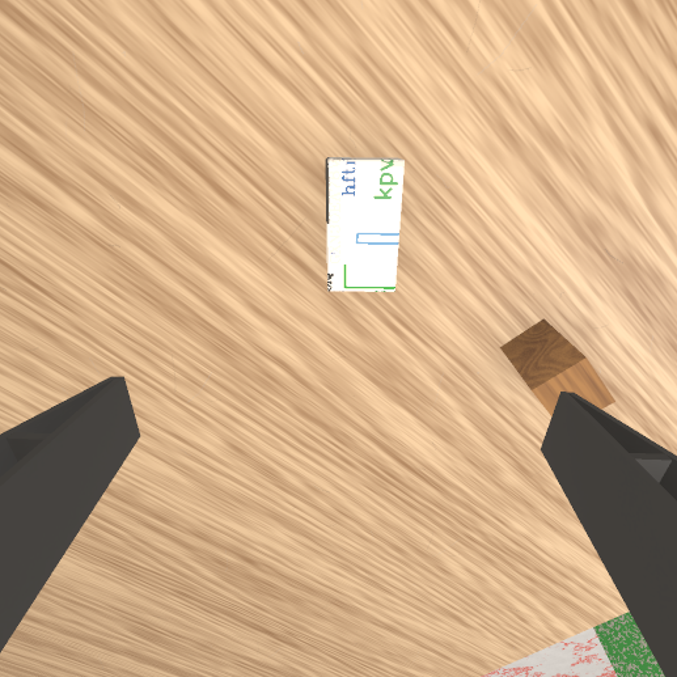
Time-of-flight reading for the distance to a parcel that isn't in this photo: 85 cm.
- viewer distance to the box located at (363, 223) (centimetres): 17.9
